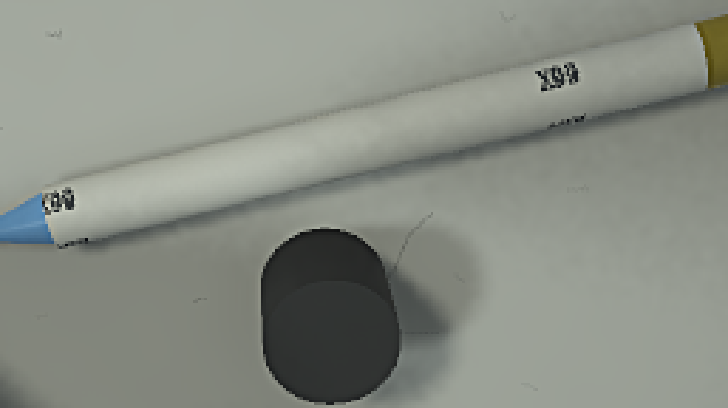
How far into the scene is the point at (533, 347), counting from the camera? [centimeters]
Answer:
26.3cm
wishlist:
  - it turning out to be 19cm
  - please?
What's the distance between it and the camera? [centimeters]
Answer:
26.3cm
